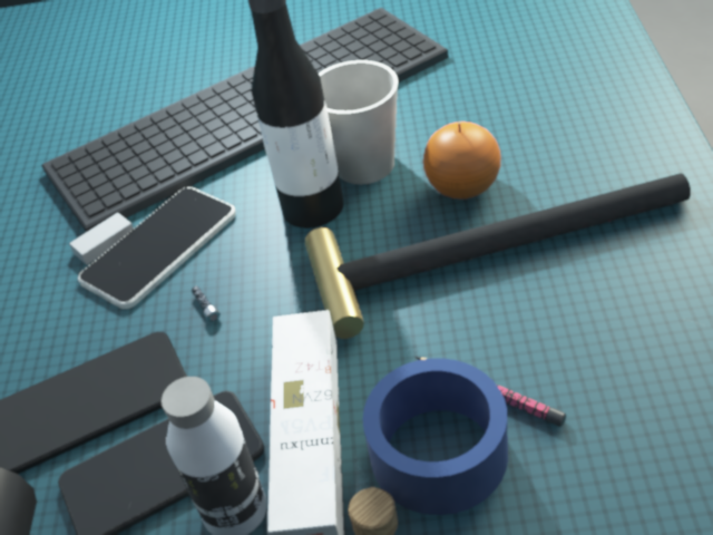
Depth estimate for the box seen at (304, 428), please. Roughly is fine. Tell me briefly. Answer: The camera is separated from the box seen at (304, 428) by 65 centimeters.
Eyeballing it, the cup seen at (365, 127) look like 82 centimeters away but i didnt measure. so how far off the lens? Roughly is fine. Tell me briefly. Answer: The cup seen at (365, 127) is at a depth of 83 centimeters.
